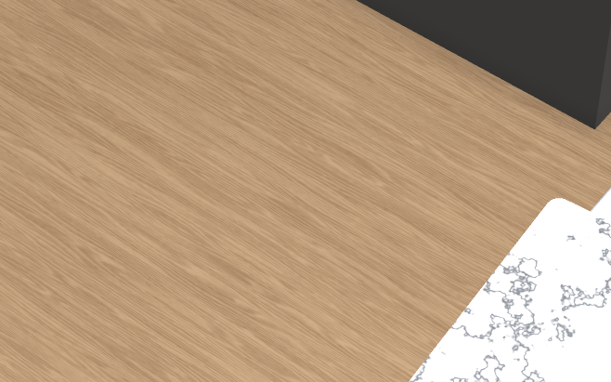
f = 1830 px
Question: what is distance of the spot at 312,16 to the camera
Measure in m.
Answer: about 3.13 metres

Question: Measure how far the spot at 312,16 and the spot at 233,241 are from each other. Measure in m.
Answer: about 0.5 metres

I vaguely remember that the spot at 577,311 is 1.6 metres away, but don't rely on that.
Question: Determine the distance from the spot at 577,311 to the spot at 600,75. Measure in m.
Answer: about 1.24 metres

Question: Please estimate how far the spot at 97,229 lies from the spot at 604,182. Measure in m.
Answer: about 0.8 metres

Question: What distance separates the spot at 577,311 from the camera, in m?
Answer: about 1.67 metres

